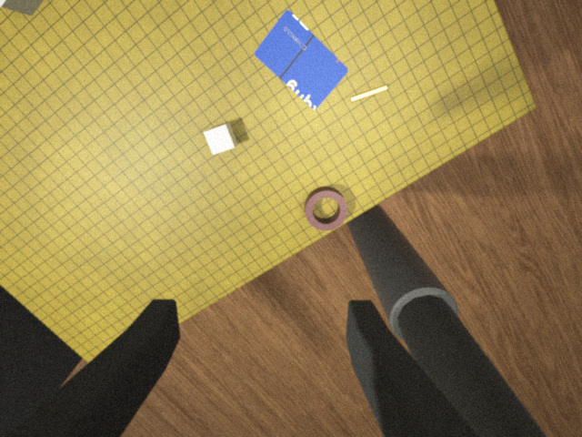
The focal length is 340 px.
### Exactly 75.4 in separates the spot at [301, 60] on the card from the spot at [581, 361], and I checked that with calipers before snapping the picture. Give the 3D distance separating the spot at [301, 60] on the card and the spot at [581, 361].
It comes to 75.4 in.

